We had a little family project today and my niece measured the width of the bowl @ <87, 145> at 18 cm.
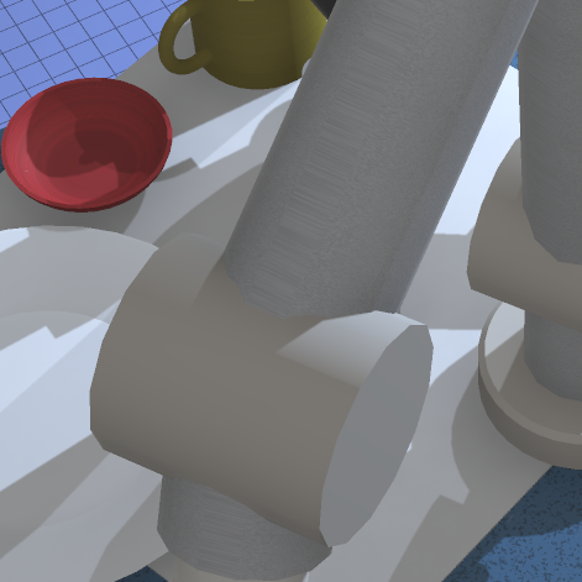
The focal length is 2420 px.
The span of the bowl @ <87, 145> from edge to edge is 18 cm.
